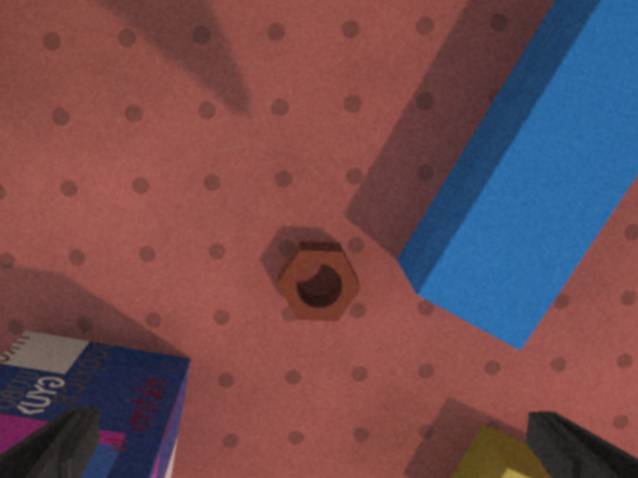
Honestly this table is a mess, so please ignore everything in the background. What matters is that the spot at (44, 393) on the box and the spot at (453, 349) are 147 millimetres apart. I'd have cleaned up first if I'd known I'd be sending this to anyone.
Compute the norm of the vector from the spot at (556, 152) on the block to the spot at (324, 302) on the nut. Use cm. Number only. 9.5
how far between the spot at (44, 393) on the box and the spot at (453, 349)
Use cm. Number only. 14.7
